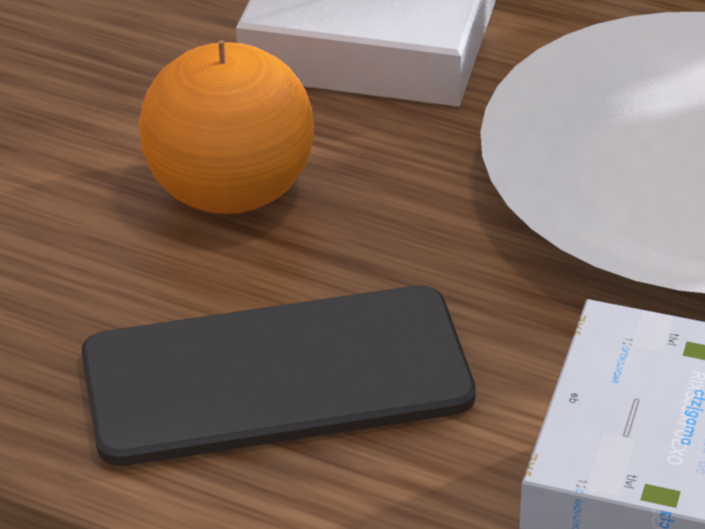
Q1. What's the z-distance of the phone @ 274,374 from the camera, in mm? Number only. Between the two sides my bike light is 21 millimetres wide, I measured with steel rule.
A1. 819

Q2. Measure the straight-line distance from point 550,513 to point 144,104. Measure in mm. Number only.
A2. 283

